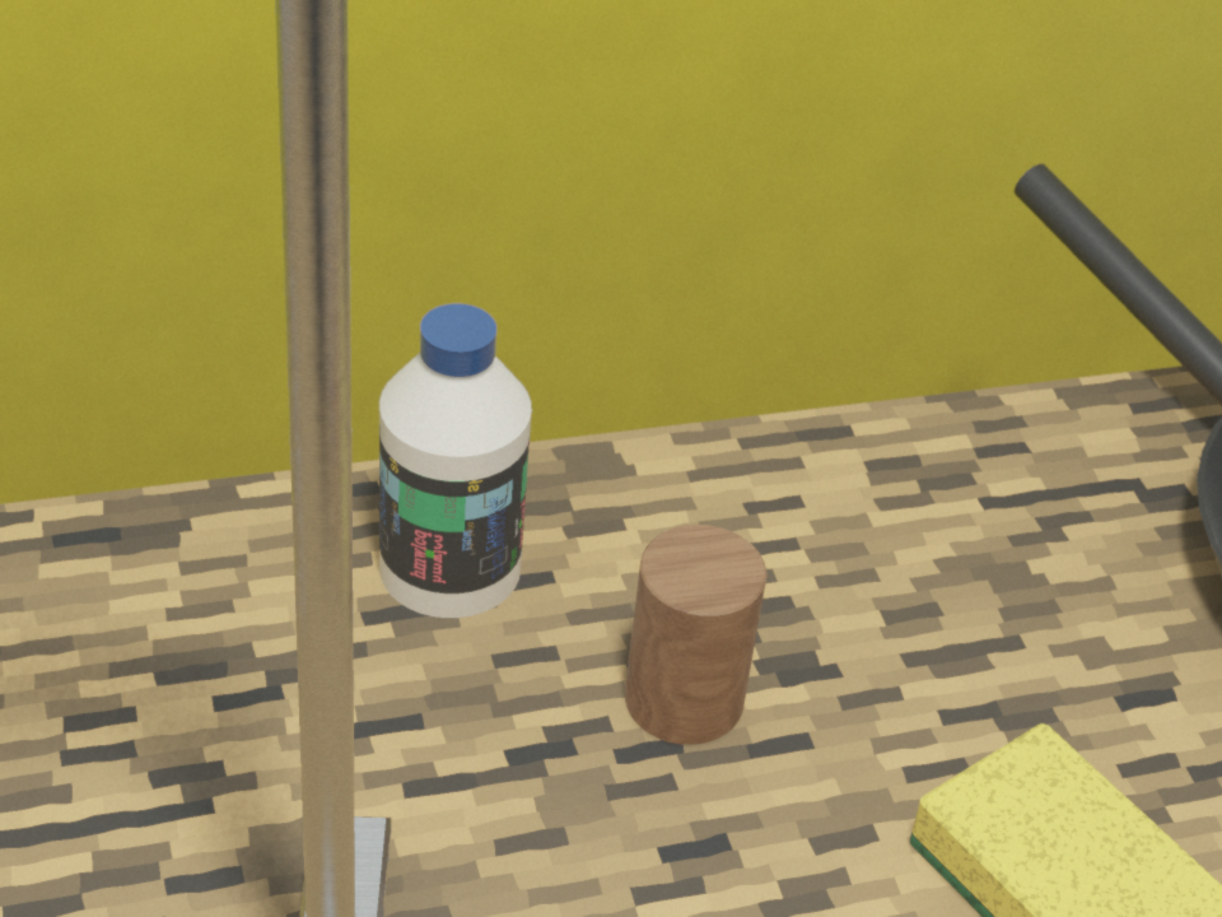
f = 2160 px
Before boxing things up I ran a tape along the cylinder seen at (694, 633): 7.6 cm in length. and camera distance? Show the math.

Actual span = 7.6 cm, as given
Edge pixels: (681, 742), (708, 525)
Span in pixels = √((708 − 681)² + (742 − 525)²) = 219 px
Distance = focal length × actual span / span in pixels = 2160 × 7.6 / 219 = 75.0 cm
